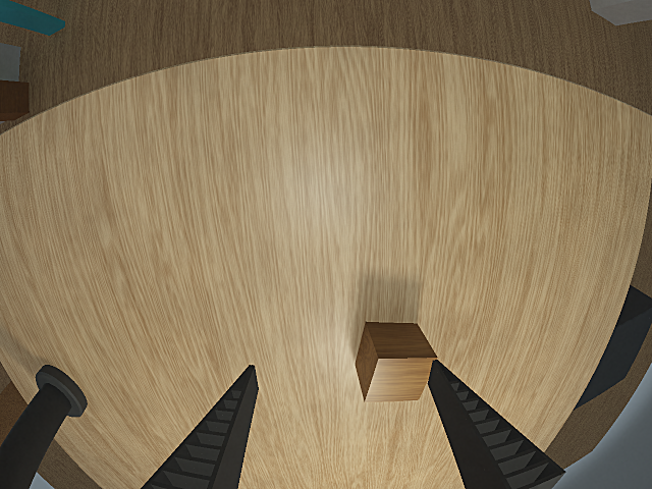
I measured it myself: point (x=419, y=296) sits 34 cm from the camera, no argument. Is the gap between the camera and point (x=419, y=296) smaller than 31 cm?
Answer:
No
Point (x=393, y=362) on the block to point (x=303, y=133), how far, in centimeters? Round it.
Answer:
24 cm
